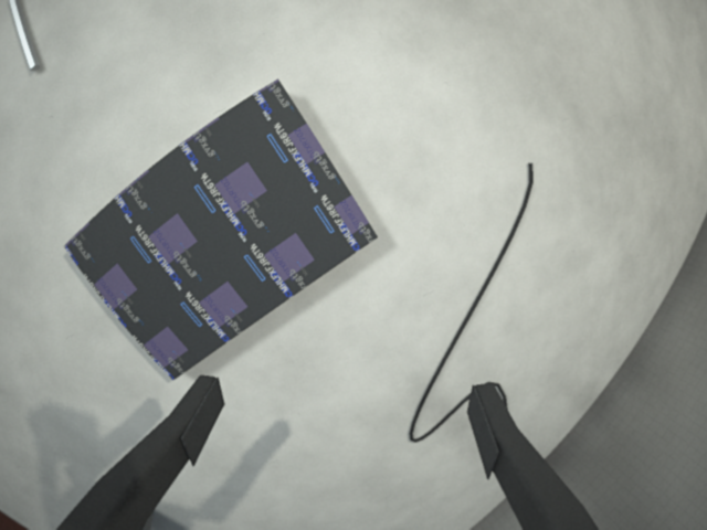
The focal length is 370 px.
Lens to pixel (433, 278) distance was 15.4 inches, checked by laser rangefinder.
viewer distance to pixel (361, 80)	12.5 inches
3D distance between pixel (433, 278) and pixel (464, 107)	7.3 inches
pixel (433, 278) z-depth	15.4 inches
